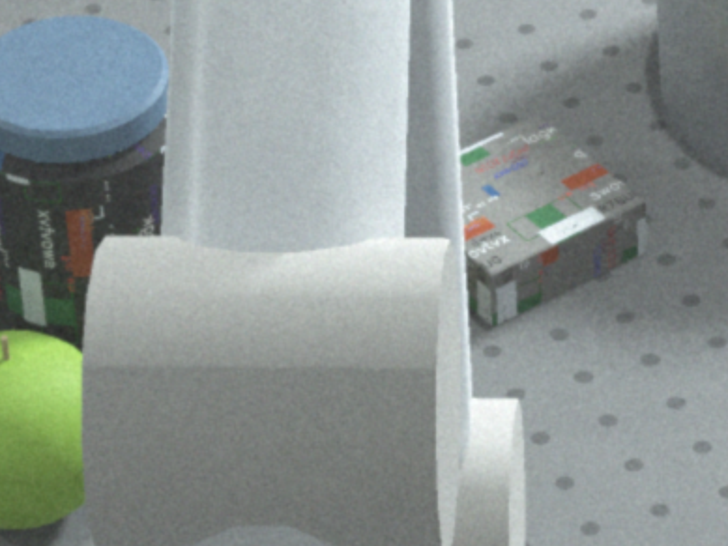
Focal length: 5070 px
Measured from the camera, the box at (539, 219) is 1.96 m away.
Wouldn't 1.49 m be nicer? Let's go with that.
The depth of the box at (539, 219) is 1.96 m.
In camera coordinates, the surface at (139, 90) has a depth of 1.85 m.
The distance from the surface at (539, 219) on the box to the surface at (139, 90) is 0.19 m.
